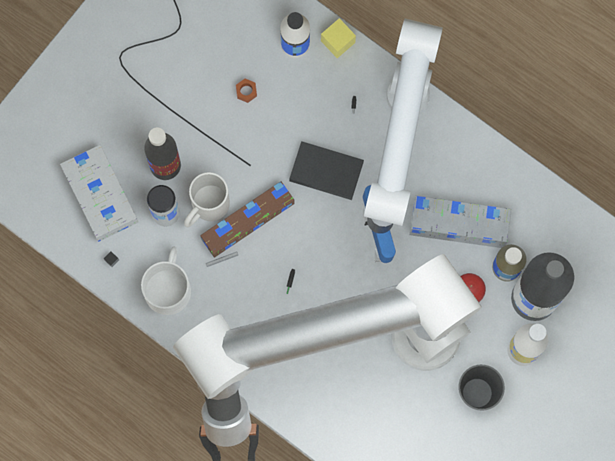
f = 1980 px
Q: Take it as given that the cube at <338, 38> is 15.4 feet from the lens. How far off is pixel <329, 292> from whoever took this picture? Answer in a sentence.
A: It's 15.2 feet away.
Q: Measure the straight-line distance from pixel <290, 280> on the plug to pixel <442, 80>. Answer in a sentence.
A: I get 4 feet.
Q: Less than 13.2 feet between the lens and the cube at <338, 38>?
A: nope
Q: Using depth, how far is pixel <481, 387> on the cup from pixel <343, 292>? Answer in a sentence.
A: I get 1.3 feet.
